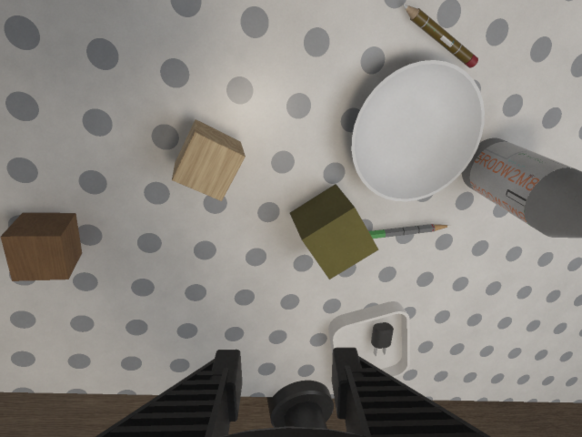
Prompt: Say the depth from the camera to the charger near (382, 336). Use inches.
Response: Approximately 19.1 in.

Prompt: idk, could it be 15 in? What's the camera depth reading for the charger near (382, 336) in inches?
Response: Approximately 19.1 in.

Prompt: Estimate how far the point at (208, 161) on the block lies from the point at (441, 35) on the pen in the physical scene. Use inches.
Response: Approximately 9.2 in.

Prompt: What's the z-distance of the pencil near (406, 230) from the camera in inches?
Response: Approximately 17 in.

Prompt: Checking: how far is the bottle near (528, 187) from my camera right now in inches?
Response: Approximately 13.2 in.

